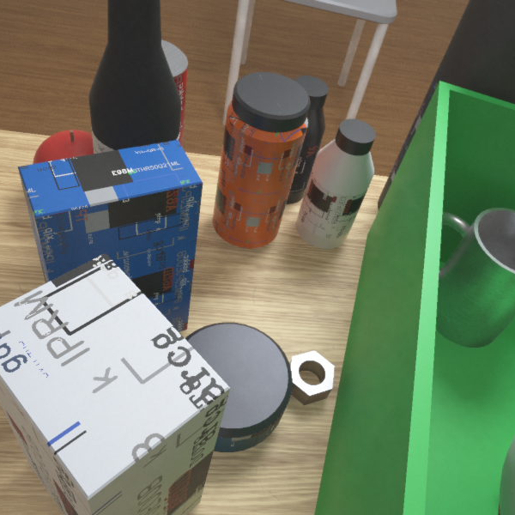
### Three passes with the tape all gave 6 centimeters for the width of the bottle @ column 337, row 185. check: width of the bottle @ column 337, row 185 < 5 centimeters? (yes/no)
no

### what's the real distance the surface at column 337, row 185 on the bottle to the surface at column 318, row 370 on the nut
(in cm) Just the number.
18

